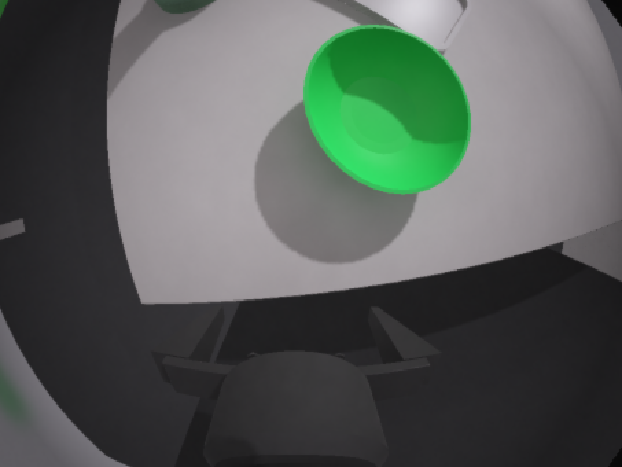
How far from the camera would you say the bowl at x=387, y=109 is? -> About 17.1 centimetres from the camera.
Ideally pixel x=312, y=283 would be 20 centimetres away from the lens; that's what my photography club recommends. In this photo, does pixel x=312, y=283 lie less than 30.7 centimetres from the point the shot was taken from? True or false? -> True.
